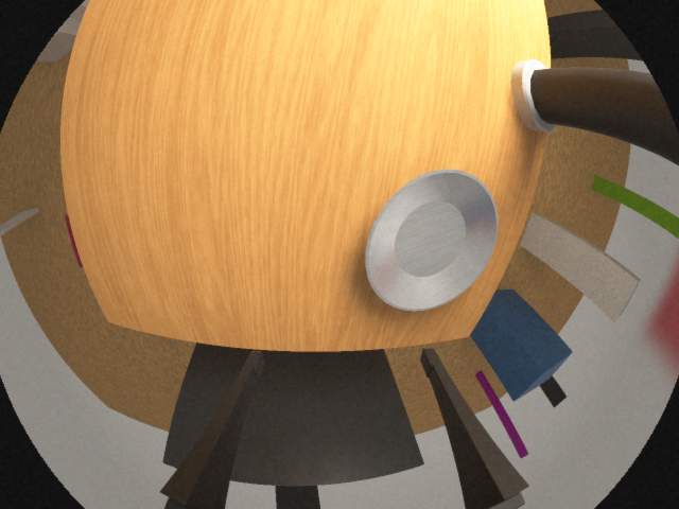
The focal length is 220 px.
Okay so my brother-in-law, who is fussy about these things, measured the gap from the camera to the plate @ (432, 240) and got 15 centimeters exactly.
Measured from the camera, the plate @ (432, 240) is 15 centimeters away.
